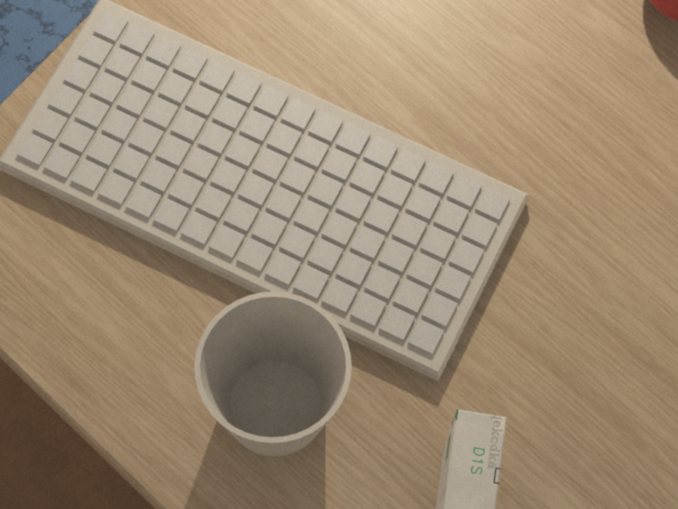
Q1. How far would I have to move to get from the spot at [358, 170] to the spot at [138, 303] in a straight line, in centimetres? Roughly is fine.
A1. 16 centimetres

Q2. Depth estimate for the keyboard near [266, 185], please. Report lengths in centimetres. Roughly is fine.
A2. 99 centimetres

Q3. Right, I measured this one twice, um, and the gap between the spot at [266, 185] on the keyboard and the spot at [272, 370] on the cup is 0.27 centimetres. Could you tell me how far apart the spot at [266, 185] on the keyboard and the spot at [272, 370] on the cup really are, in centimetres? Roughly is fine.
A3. That 0.27 centimetres doesn't fit this picture. I'd estimate 11 centimetres.

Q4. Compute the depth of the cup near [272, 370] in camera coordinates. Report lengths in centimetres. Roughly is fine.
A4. 97 centimetres

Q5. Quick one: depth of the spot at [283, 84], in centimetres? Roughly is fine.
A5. 102 centimetres

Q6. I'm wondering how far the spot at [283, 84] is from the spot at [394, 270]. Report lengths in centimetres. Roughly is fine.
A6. 14 centimetres

